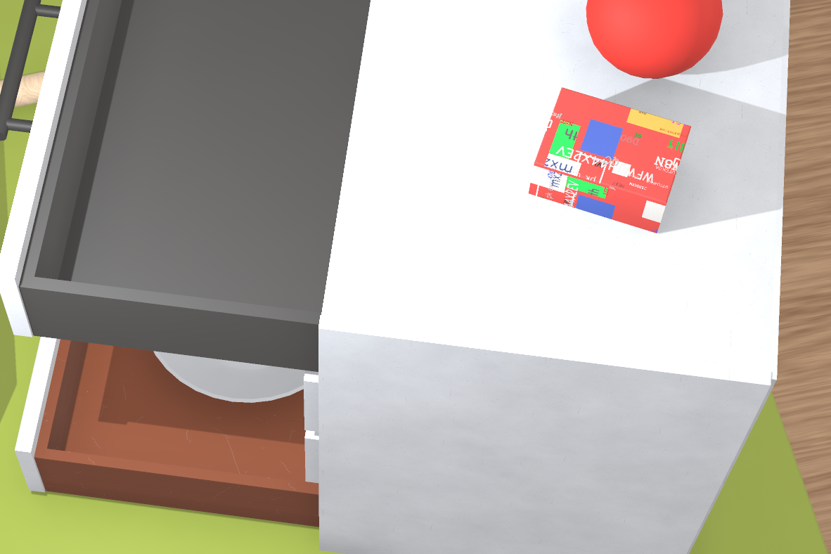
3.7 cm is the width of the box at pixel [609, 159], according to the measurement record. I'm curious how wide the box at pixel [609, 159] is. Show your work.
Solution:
Real span ≈ 3.7 cm, as given
There's nothing to calculate: the width is 3.7 cm.
